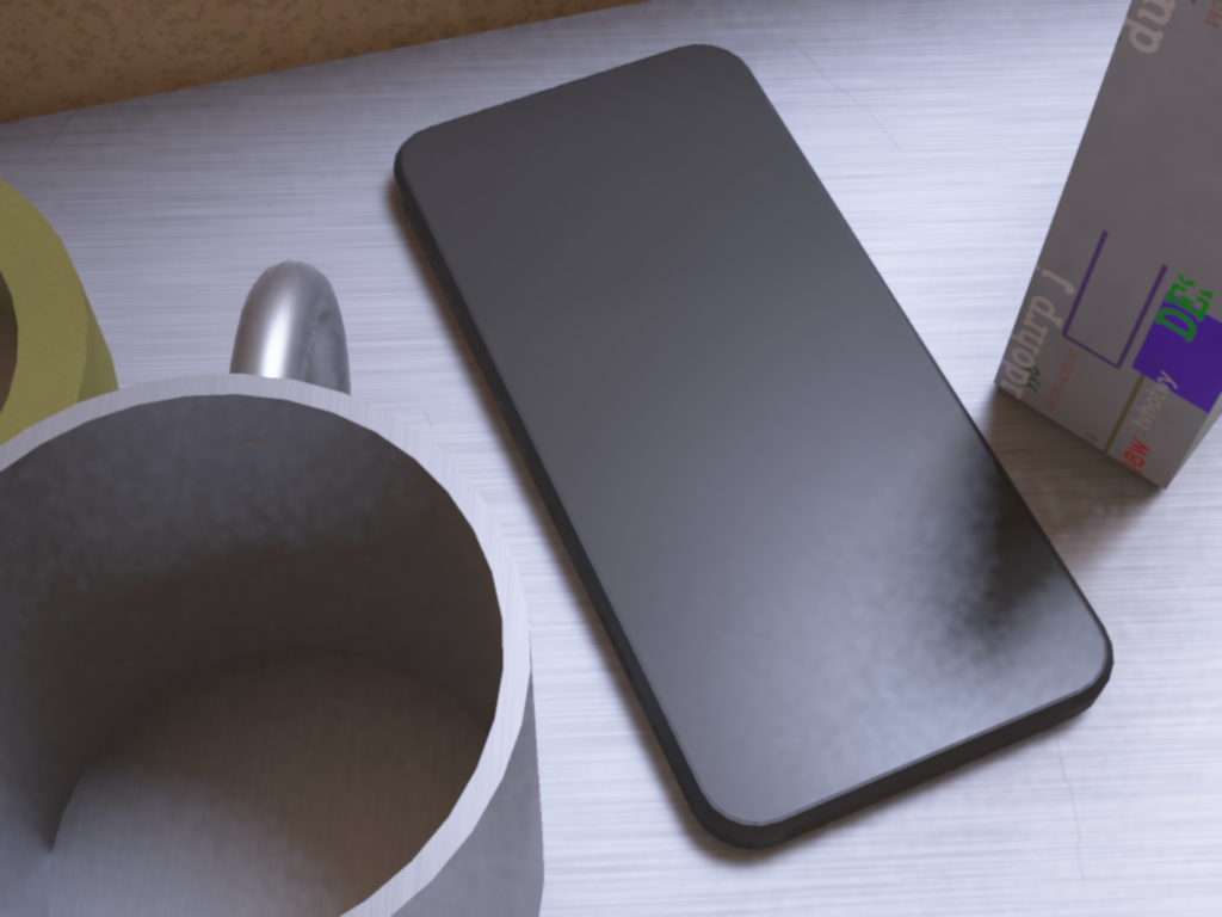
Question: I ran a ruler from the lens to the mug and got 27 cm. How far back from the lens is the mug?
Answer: The depth is 27 cm.

